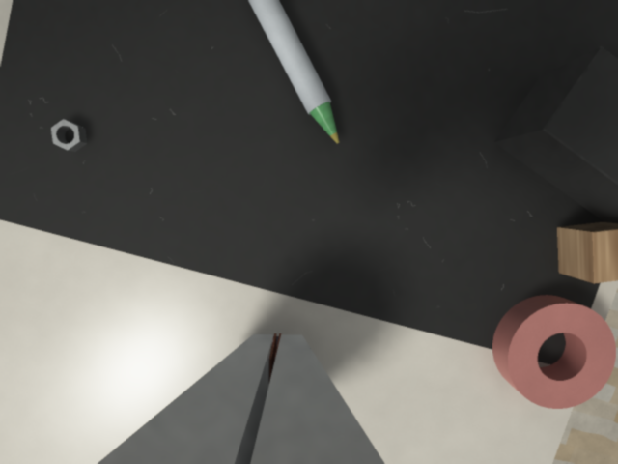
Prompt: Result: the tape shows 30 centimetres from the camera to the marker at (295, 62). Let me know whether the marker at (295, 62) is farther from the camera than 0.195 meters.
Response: Yep.

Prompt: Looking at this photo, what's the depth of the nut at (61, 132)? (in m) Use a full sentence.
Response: Seen from the camera, the nut at (61, 132) lies at a depth of 0.317 meters.

